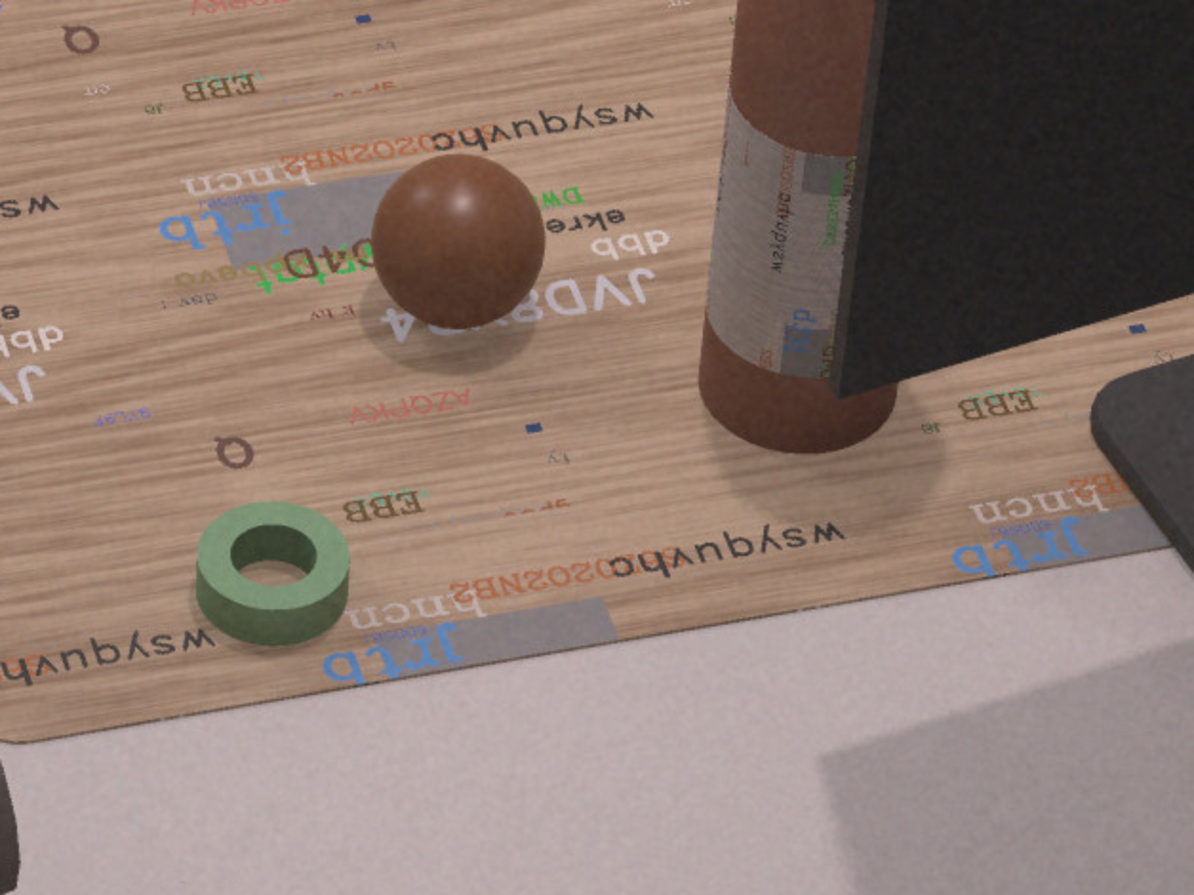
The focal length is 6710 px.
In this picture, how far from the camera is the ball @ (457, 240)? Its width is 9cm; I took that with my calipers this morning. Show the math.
Physical span = 9.0 cm (as stated)
Opposite edges: (372, 241), (545, 241)
Span in pixels = 545 - 372 = 173 px
Depth = focal length * physical span / span in pixels = 6710 * 9.0 / 173 = 349.1 cm
